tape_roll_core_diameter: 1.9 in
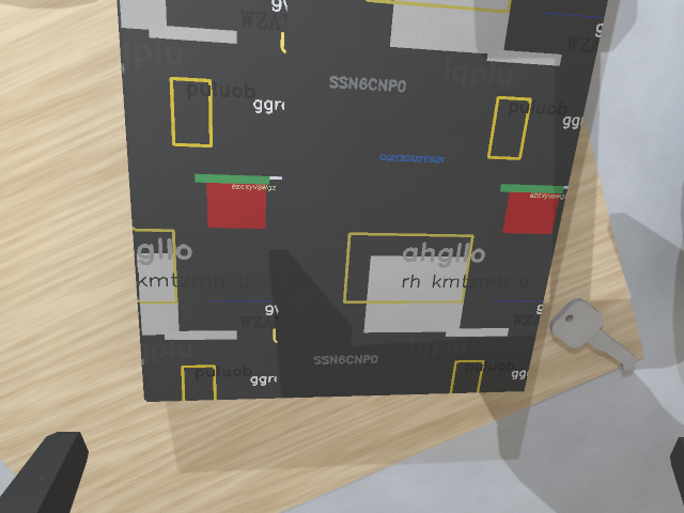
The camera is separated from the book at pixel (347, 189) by 9.1 in.
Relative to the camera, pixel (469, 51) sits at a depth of 8.5 in.
